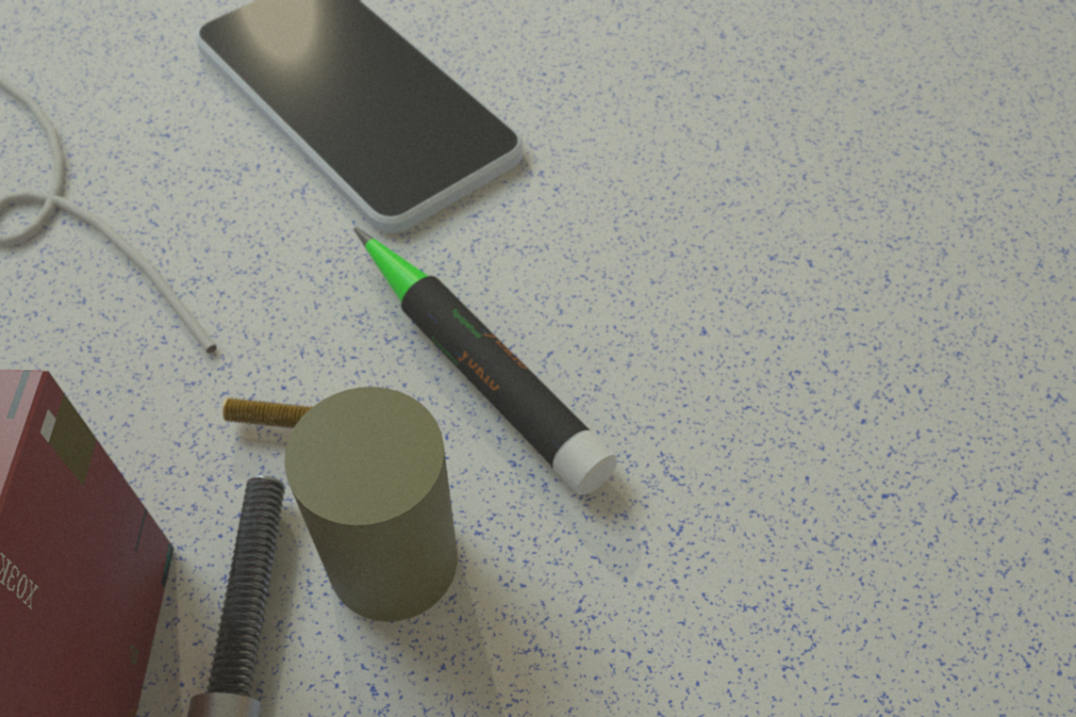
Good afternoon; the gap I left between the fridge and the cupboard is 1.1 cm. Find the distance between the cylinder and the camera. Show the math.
Real size ≈ 3.7 cm
Edge pixels: (310, 532), (447, 474)
Apparent size = √((447 - 310)² + (532 - 474)²) = 149 px
Focal length ≈ 1000 px
Distance from the camera = focal length · real size / apparent size = 1000 · 3.7 / 149 = 24.8 cm
